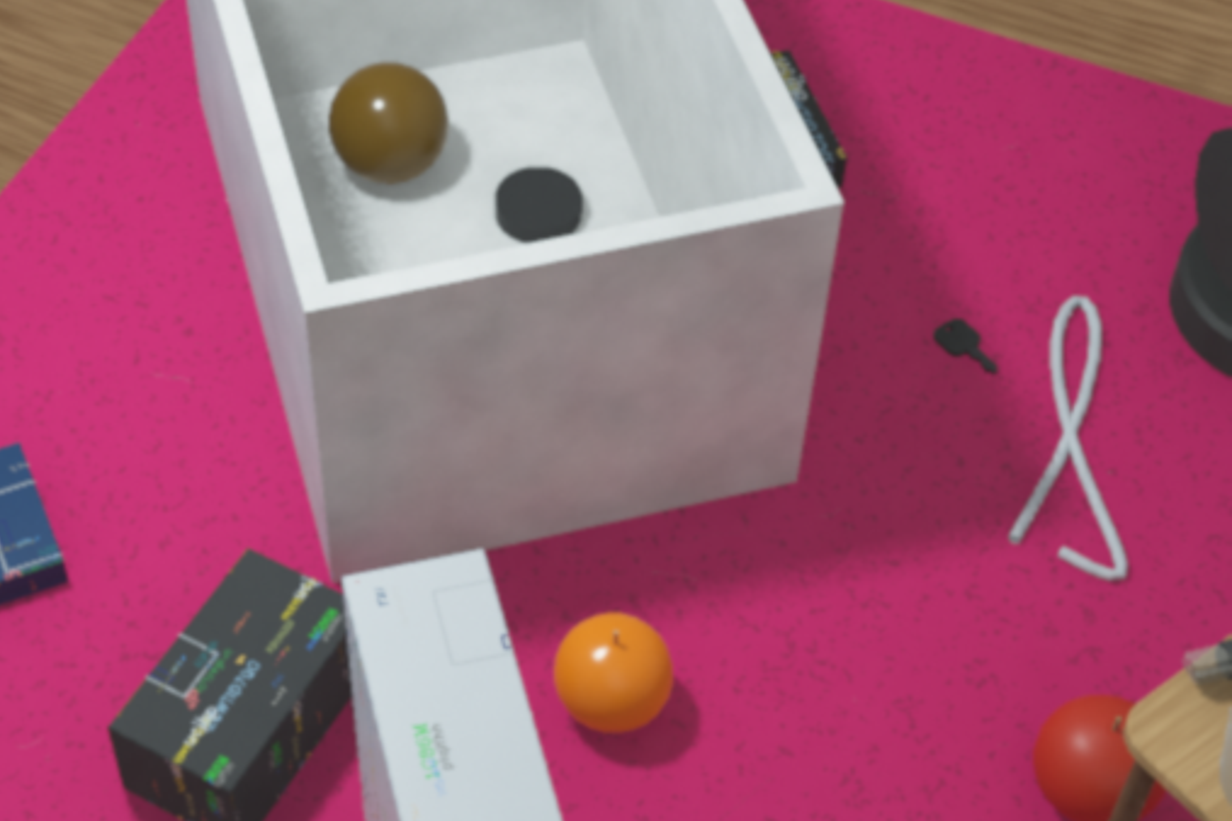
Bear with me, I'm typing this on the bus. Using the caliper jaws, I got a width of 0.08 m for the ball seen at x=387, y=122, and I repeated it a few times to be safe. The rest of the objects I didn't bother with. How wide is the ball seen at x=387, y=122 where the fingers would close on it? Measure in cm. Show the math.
Real size ≈ 8.0 cm (your figure)
There's nothing to calculate: the width is 8.0 cm.
